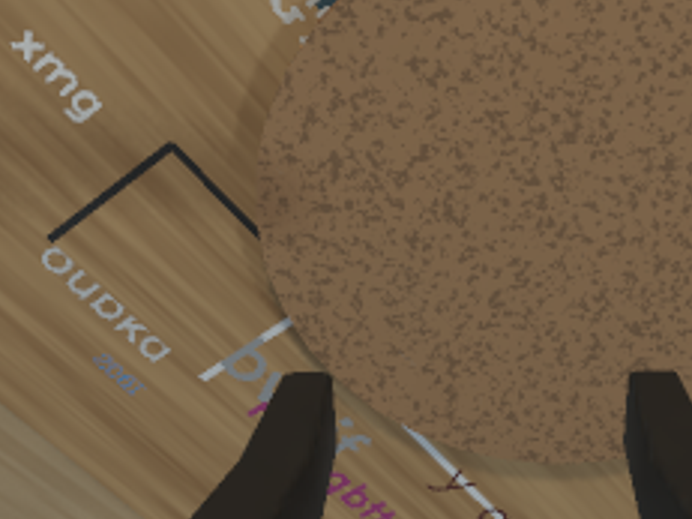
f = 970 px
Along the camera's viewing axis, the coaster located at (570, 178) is 153 millimeters out.
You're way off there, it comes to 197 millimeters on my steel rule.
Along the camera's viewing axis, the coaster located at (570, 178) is 197 millimeters out.
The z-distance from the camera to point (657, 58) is 181 millimeters.
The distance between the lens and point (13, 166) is 220 millimeters.
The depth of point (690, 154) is 190 millimeters.
